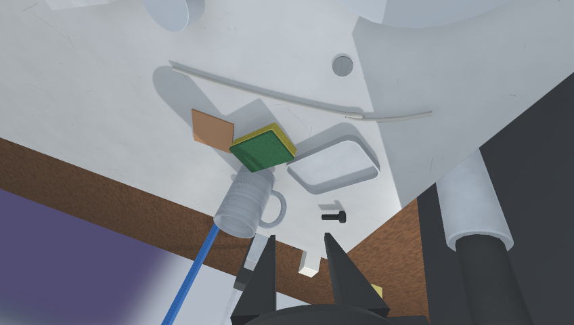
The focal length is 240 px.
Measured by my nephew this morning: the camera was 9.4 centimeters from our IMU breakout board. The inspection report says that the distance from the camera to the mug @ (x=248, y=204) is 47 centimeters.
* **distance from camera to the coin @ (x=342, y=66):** 32.9 centimeters.
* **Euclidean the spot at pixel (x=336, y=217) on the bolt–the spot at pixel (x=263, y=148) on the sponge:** 25.1 centimeters.
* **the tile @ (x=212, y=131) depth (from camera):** 48.9 centimeters.
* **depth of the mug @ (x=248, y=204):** 47 centimeters.
